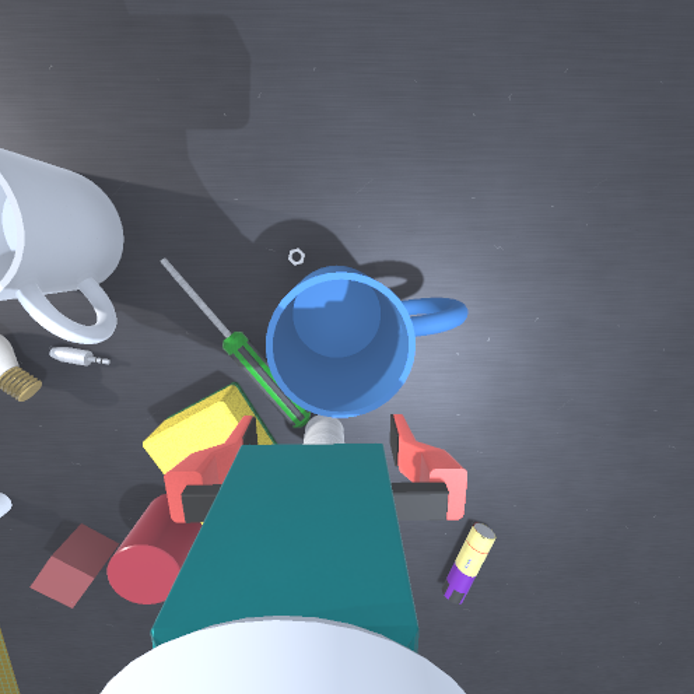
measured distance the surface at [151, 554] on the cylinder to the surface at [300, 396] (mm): 161
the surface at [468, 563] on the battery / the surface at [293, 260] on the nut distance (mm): 265
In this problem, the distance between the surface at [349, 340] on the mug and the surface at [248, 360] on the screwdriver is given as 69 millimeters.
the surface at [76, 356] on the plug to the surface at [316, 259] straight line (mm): 172
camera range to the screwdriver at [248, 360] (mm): 247
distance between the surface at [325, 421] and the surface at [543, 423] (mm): 167
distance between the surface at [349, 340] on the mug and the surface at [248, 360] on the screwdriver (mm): 69
